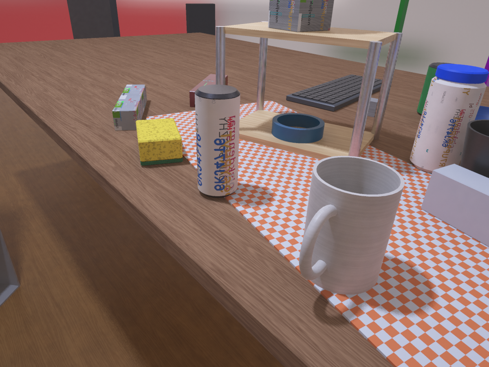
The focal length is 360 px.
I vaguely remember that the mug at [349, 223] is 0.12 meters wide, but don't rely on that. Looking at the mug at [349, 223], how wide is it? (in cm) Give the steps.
Distance ~ 31.1 cm
Edges: (306, 213), (389, 236)
Apparent span = sqrt((389 - 306)**2 + (236 - 213)**2) = 86 px
Real span = distance * apparent span / focal length = 31.1 * 86 / 360 = 7.4 cm
